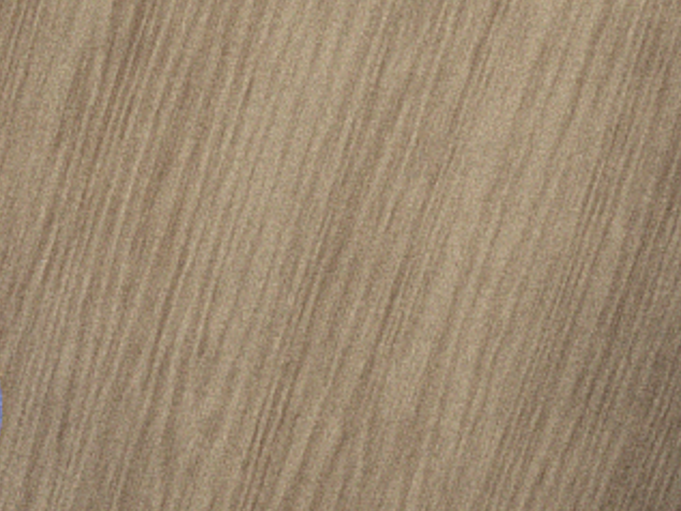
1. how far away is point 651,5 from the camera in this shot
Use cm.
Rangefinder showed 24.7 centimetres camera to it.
That's given as 24.7 centimetres.
